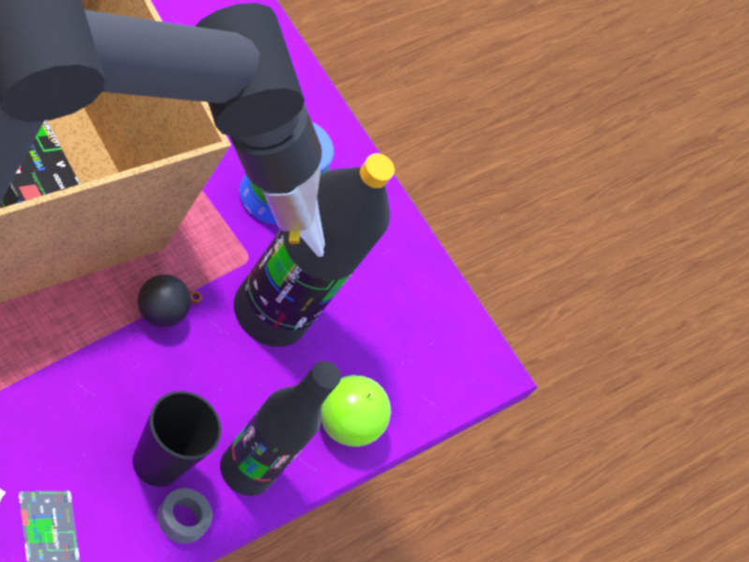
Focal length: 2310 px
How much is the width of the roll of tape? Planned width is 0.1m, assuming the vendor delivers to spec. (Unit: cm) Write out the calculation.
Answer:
Distance: about 234.8 cm
Endpoints: (164, 499), (204, 531)
Size in pixels = sqrt((204 - 164)^2 + (531 - 499)^2) = 51 px
Real size = distance * size in pixels / focal length = 234.8 * 51 / 2310 = 5.2 cm
